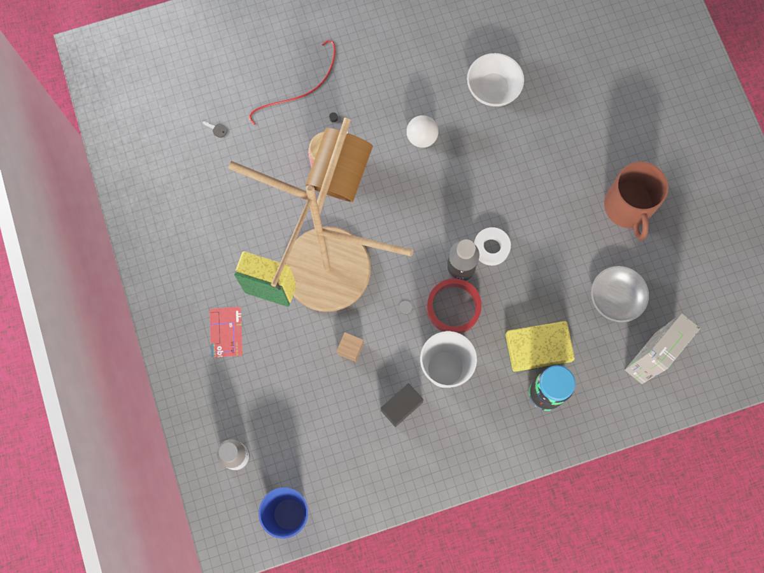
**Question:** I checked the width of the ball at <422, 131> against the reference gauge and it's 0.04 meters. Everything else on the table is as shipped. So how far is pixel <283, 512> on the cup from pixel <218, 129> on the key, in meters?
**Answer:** I get 0.5 meters.

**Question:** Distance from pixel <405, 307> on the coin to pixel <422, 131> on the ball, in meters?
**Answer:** It comes to 0.23 meters.

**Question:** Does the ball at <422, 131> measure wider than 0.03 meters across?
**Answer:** yes

